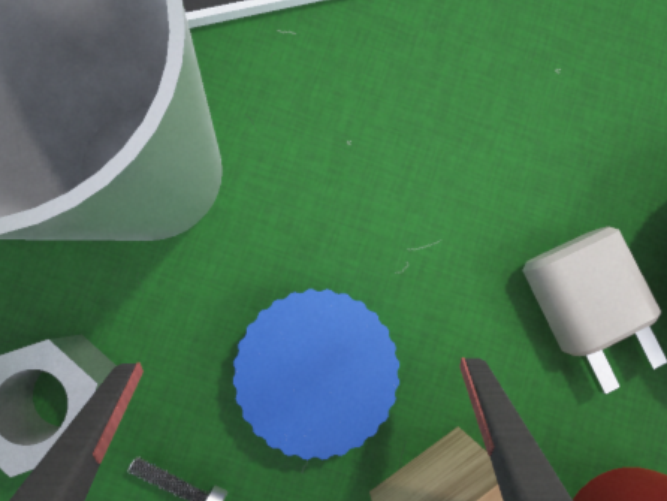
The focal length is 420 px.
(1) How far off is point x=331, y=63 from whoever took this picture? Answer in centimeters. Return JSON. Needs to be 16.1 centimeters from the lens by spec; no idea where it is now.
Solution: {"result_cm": 18}
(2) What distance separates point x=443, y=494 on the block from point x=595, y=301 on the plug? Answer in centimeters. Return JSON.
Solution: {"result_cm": 8.9}
